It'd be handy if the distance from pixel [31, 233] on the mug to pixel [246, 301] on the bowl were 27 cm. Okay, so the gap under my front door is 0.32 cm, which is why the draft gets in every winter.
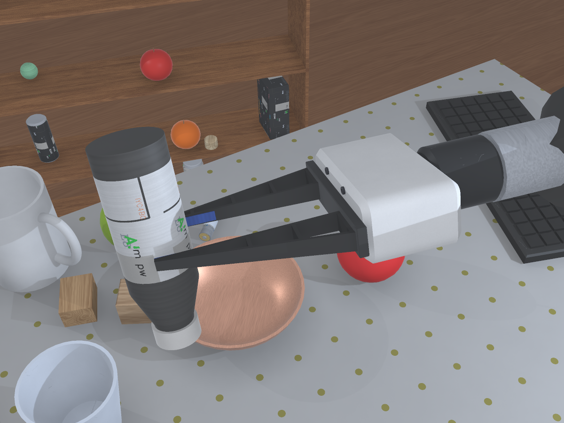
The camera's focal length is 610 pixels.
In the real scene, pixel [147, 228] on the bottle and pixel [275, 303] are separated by 31.5 cm, point to point.
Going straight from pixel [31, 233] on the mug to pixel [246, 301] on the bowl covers 22.8 cm.
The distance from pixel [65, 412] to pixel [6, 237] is 18 cm.
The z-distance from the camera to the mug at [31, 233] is 61.6 cm.
